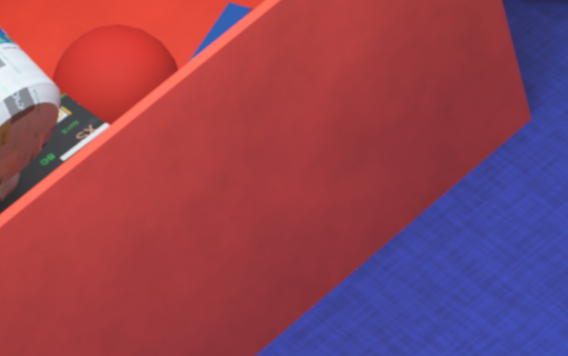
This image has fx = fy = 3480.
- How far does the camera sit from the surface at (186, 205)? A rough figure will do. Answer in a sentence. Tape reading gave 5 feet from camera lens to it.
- The answer is 5 feet.
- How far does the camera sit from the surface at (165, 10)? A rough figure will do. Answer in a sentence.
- It's 6 feet away.
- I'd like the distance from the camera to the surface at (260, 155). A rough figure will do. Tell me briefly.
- 5 feet from the camera.
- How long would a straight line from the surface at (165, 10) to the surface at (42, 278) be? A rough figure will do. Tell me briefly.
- Straight line: 1 foot.
